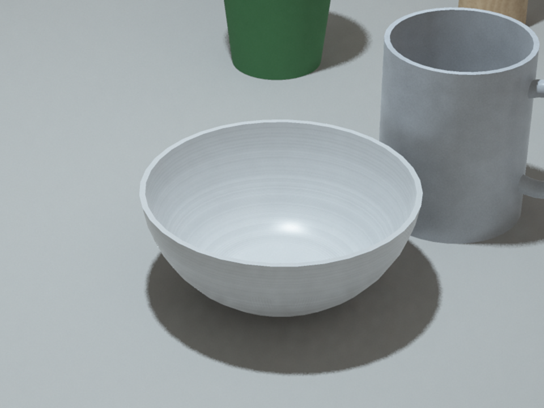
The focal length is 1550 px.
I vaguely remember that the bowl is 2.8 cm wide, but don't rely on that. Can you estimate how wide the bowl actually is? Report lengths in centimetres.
13.6 cm
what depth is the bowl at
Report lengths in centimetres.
86.9 cm
